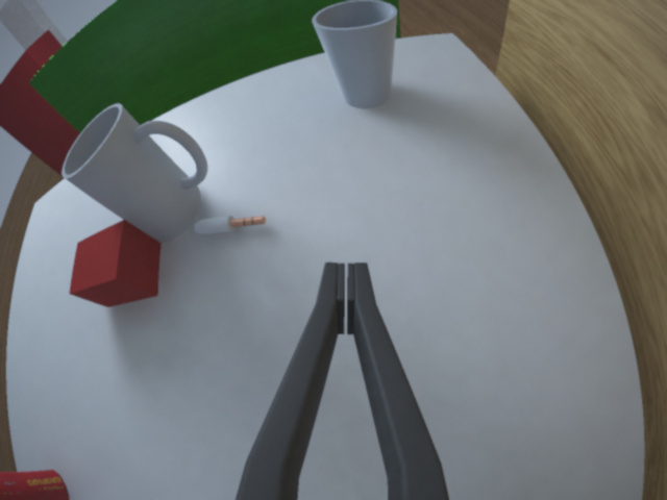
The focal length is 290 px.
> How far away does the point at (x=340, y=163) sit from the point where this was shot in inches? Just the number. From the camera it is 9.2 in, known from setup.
9.2
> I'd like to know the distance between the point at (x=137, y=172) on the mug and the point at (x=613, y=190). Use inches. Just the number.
17.7
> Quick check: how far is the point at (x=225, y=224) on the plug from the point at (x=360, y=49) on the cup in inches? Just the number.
6.8
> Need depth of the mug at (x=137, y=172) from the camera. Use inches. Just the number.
6.8
